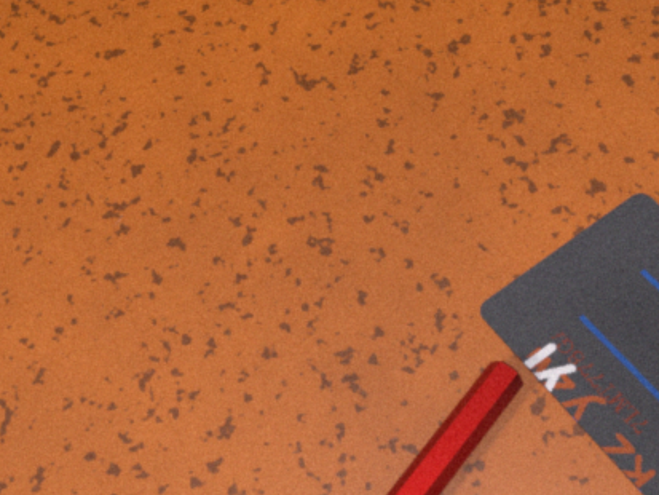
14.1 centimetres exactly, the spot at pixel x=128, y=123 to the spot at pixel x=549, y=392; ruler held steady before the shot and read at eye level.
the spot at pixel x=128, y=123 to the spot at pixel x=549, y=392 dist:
14.1 centimetres
